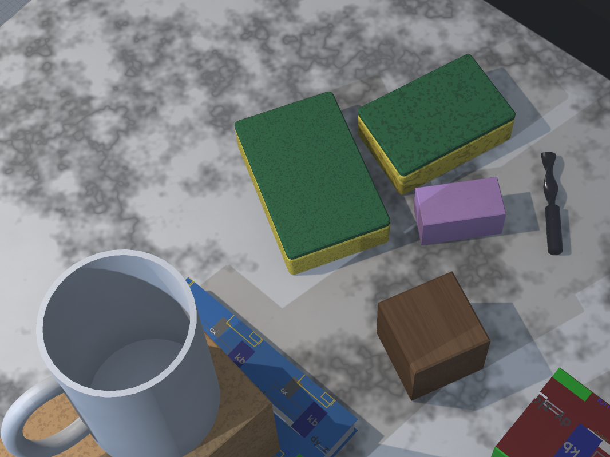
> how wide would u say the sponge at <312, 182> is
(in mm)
76 mm
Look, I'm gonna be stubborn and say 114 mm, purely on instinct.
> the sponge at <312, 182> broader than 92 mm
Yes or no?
no
